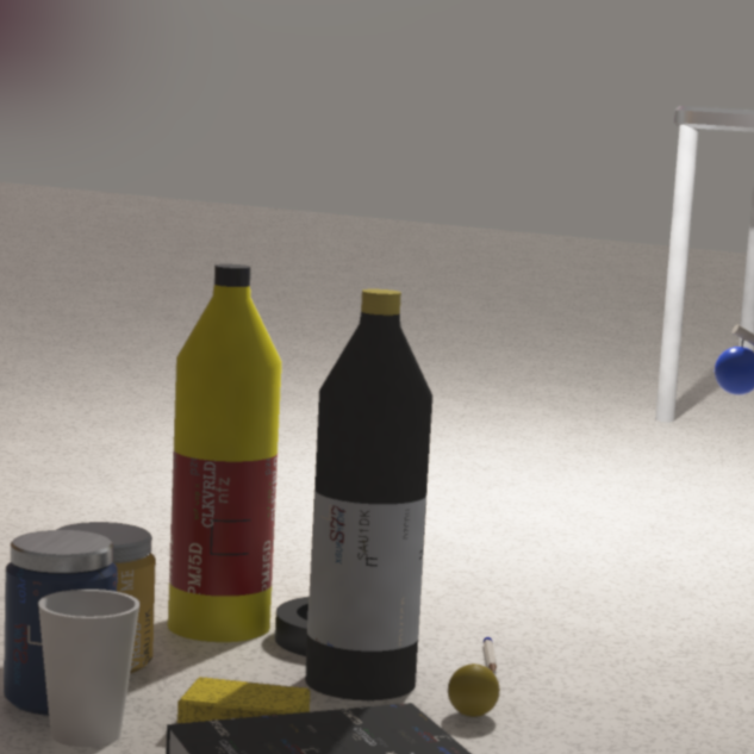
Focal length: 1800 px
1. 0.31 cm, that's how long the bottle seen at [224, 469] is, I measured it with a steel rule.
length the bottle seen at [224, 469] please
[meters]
0.31 cm can't be right. It looks like about 0.31 m.
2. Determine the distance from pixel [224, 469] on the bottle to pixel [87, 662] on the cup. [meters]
0.28 m
